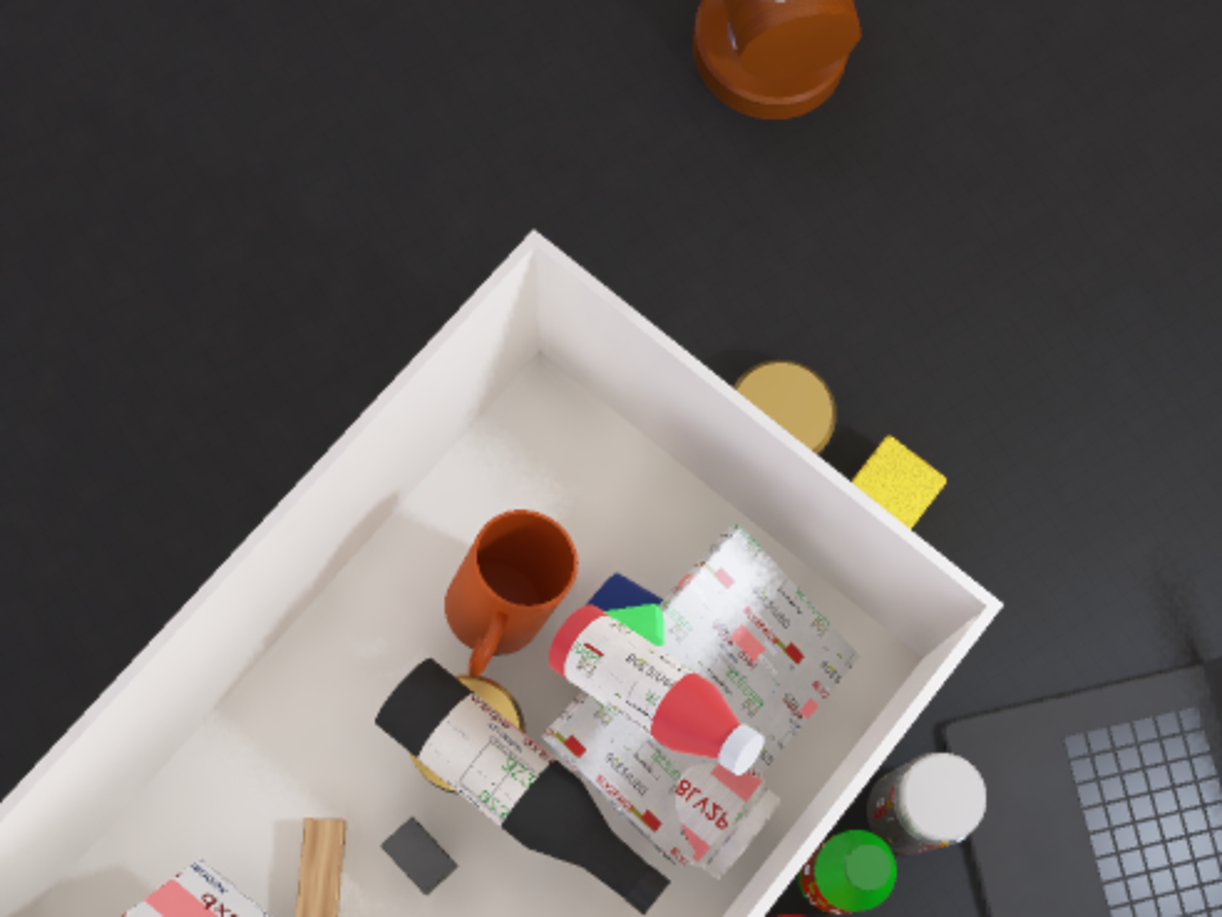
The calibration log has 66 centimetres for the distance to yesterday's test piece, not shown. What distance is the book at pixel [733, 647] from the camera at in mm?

1265

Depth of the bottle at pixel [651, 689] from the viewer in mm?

1142

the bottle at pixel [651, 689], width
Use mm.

50

